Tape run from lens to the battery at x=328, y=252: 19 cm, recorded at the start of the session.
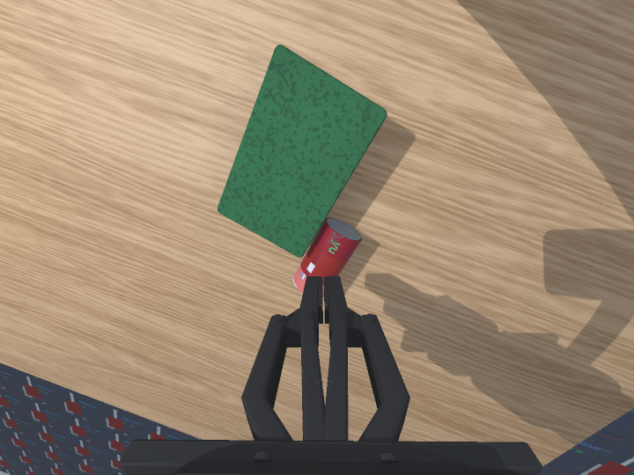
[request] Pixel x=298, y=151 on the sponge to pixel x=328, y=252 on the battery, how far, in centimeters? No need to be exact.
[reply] 8 cm
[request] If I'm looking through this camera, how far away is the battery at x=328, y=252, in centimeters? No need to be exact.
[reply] 19 cm
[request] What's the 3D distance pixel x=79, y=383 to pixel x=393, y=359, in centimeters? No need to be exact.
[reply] 57 cm
